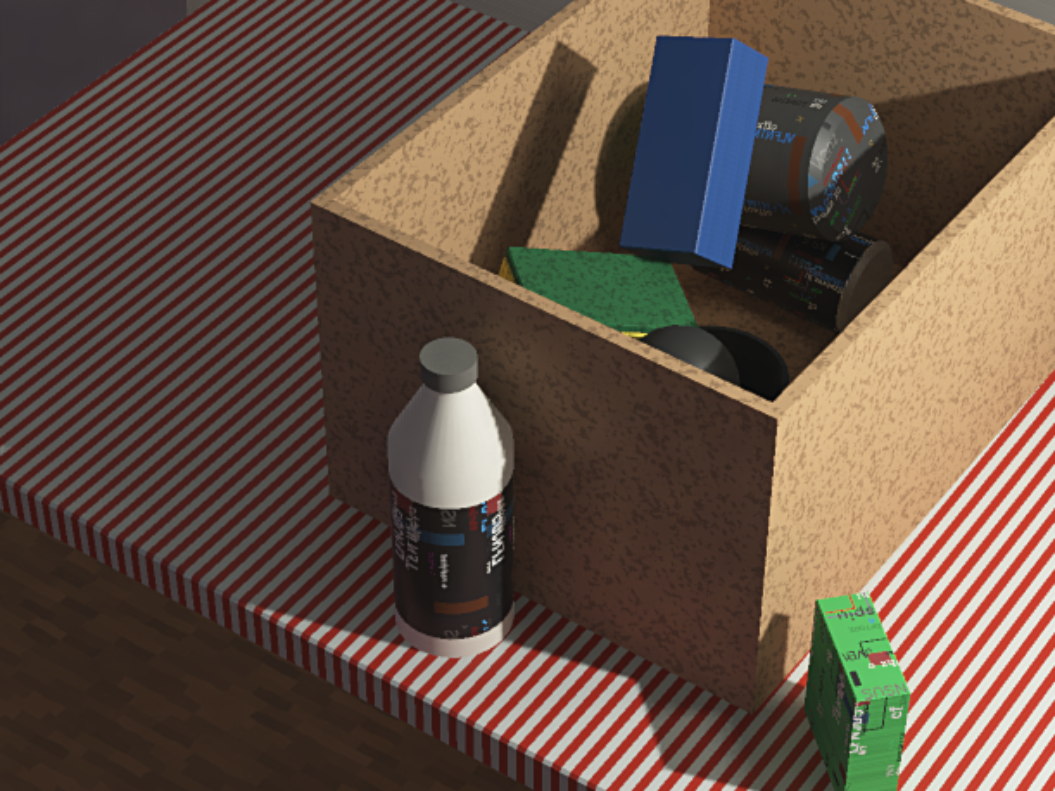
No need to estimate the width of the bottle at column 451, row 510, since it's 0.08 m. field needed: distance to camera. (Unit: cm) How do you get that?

Physical size = 8.0 cm (from the question)
Edge pixels: (391, 499), (512, 497)
Size in the image = √((512 − 391)² + (499 − 497)²) = 121 px
Focal length ≈ 2660 px
Depth = focal length × physical size / size in the image = 2660 × 8.0 / 121 = 175.9 cm
